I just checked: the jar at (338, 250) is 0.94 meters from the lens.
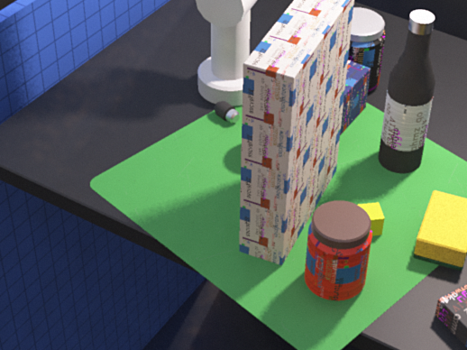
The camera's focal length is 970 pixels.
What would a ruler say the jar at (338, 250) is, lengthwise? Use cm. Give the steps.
Distance ≈ 94.0 cm (from the question)
Opposite edges: (331, 300), (344, 201)
Apparent span = √((344 - 331)² + (300 - 201)²) = 100 px
Actual span = distance · apparent span / focal length = 94.0 · 100 / 970 = 9.7 cm
